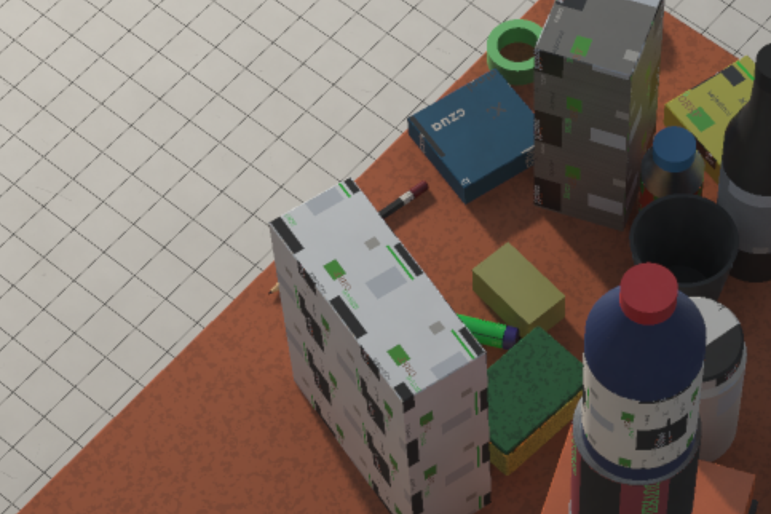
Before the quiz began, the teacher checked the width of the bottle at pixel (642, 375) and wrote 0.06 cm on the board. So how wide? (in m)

I think there's been a mix-up: it looks like 0.06 m, not 0.06 cm.

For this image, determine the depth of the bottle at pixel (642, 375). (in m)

1.41 m

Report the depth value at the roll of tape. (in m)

2.01 m

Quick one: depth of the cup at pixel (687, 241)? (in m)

1.89 m

